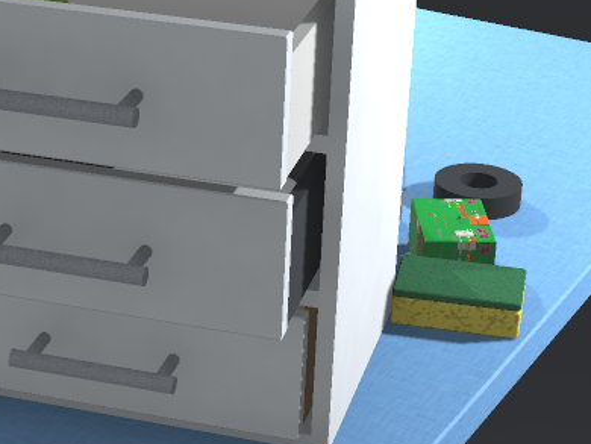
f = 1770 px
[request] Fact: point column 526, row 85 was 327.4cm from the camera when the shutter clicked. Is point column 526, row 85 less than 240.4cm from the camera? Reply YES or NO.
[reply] NO
